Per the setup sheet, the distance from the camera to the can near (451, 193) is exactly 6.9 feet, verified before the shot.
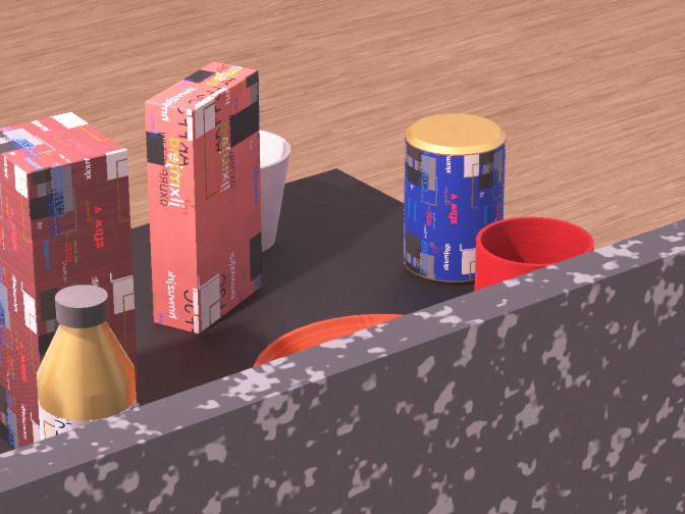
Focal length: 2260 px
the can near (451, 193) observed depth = 6.9 feet.
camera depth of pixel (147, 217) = 14.5 feet.
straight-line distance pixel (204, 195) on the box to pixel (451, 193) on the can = 0.8 feet.
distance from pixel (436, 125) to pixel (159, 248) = 1 foot.
